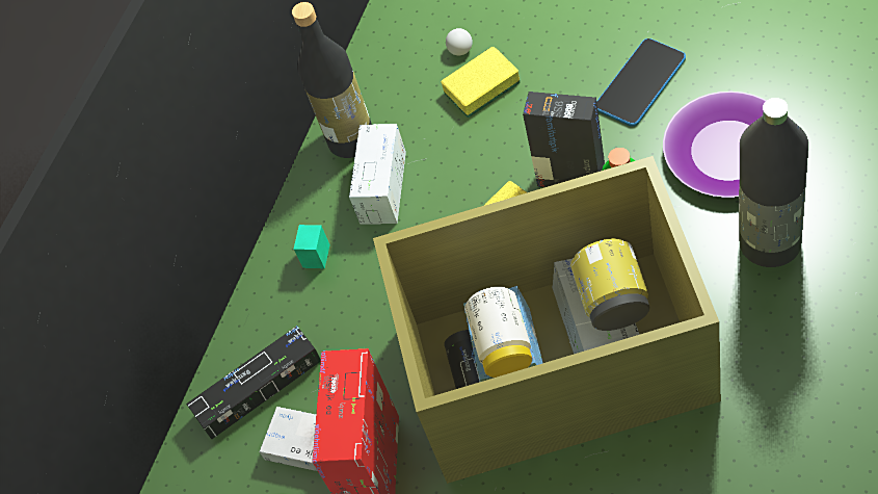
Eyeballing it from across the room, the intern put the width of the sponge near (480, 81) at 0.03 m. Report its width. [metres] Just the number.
0.07
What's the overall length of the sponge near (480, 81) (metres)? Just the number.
0.11
